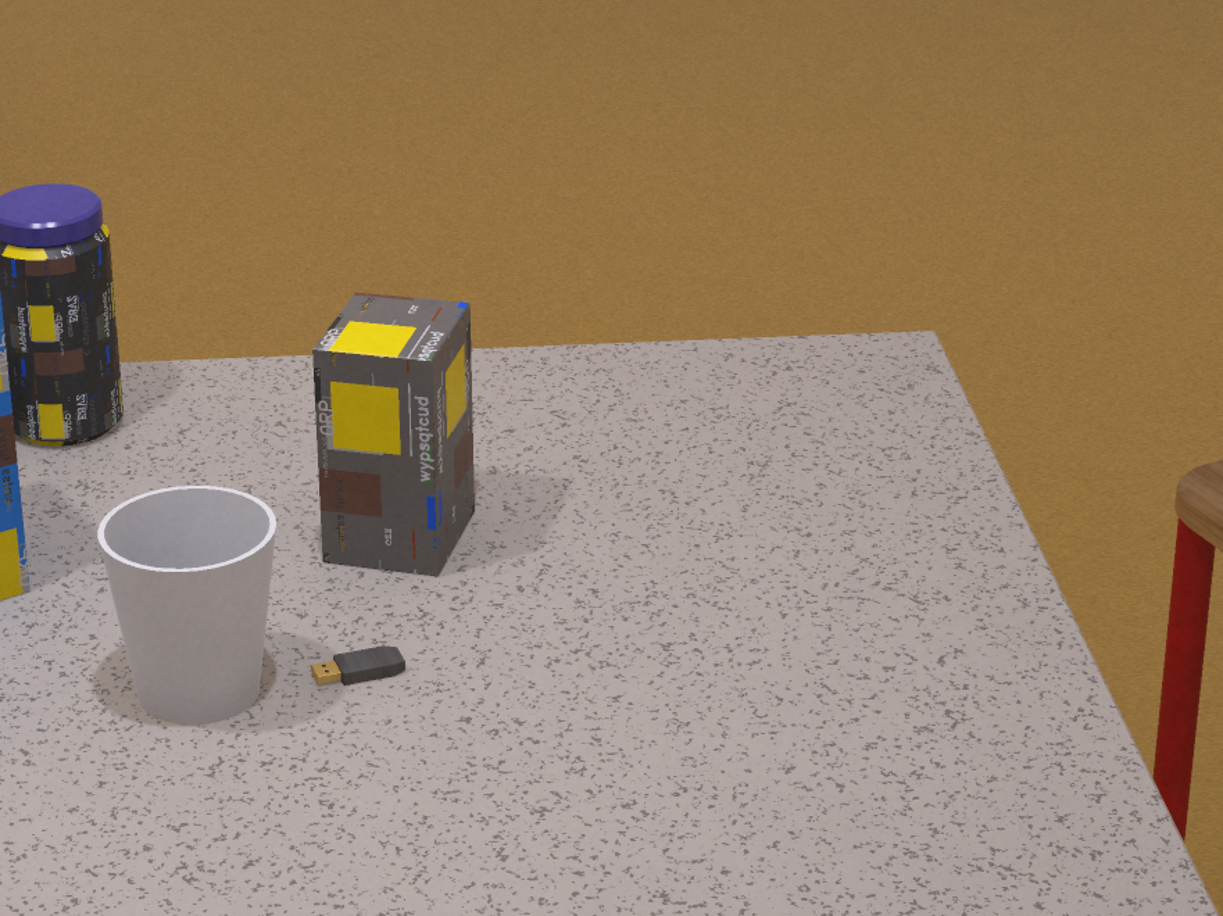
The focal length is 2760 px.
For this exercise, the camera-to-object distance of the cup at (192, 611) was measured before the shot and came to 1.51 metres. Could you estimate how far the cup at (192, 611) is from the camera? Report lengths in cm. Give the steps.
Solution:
Distance from the camera ≈ 151.0 cm (from the question)
There's nothing to calculate: the depth is 151.0 cm.
